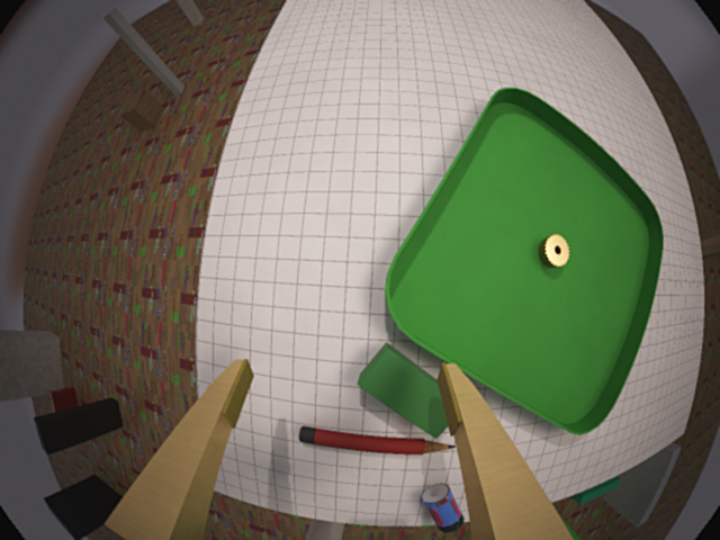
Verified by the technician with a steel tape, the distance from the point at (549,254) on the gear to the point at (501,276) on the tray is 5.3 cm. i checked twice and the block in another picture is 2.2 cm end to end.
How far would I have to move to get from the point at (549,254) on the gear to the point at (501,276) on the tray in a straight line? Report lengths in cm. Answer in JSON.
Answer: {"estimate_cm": 5.3}
